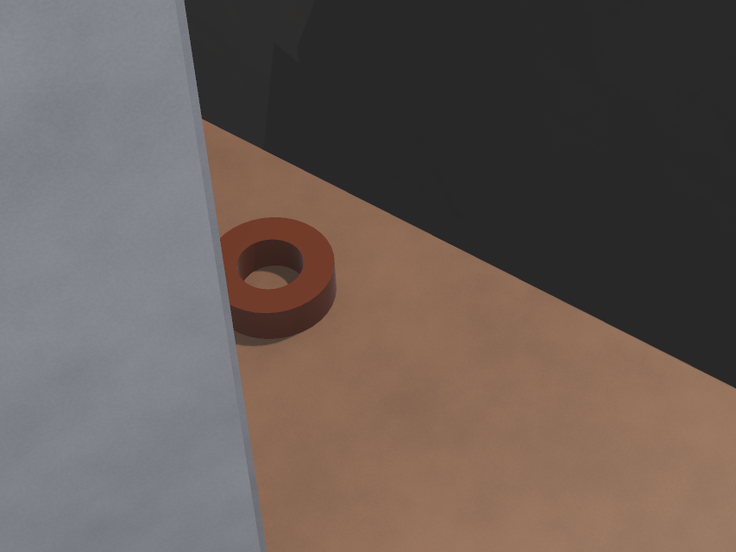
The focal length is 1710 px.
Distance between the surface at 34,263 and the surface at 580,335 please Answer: 42.5 cm
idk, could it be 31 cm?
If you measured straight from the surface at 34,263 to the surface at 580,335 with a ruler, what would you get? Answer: 42.5 cm
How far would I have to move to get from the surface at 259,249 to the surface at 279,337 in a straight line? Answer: 4.8 cm
